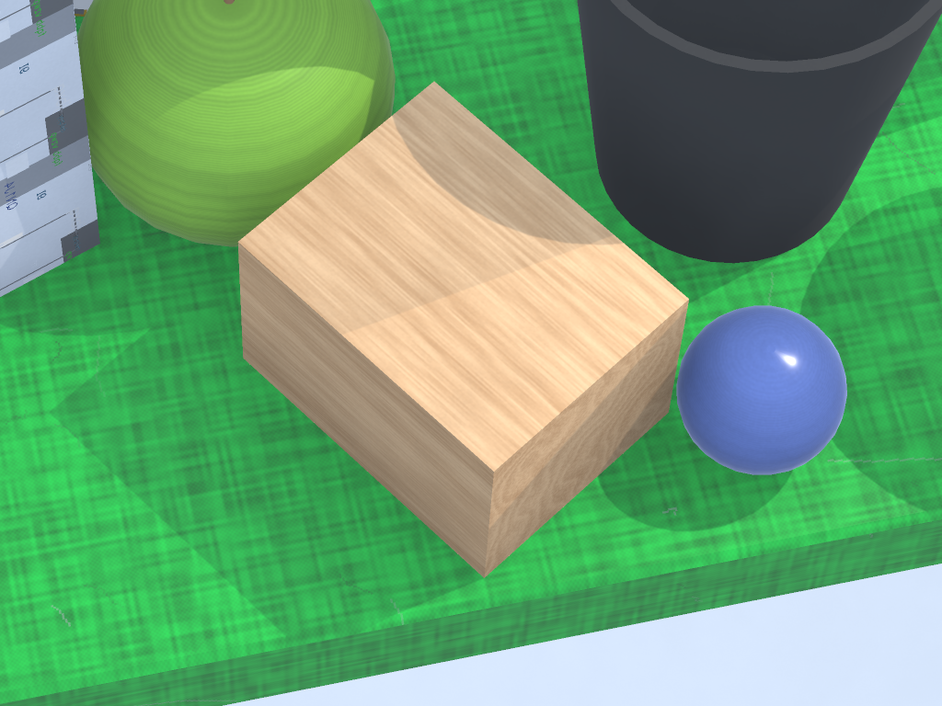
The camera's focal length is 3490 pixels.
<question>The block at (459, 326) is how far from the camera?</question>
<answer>78.3 cm</answer>
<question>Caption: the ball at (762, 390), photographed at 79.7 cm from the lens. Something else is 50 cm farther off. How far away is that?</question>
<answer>129.7 cm</answer>
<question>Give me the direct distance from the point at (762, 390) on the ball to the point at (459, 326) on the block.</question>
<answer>7.2 cm</answer>
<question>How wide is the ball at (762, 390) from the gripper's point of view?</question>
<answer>3.9 cm</answer>
